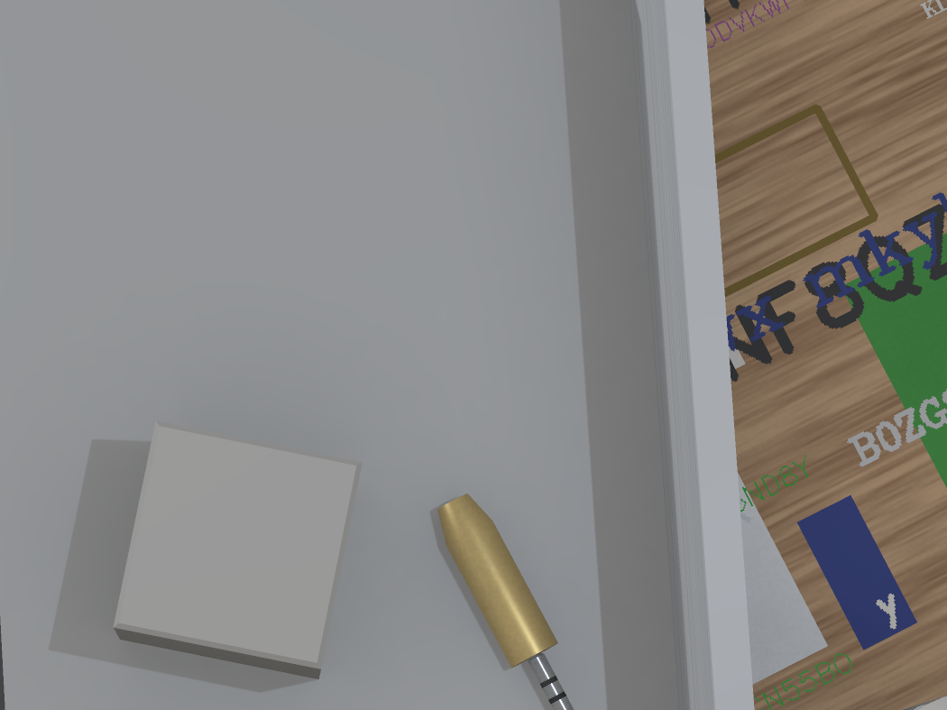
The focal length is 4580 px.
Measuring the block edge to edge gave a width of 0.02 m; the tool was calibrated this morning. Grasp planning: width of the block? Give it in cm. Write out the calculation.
Real span = 2.0 cm (as stated)
There's nothing to calculate: the width is 2.0 cm.
